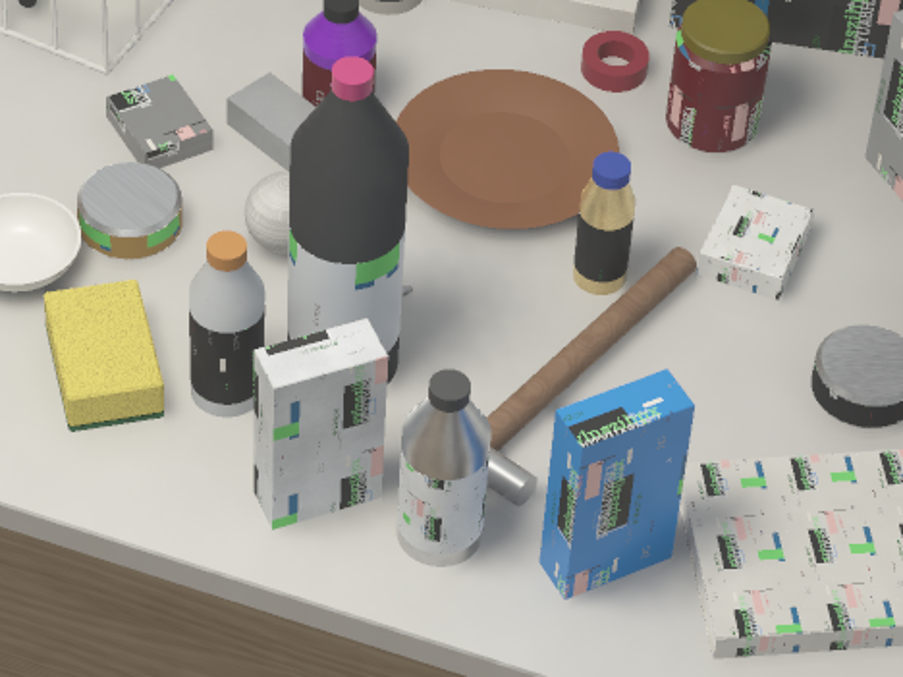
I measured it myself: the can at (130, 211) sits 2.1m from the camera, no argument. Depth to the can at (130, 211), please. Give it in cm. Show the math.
Depth = 210.0 cm, as given
No estimate is needed, so the answer is 210.0 cm.
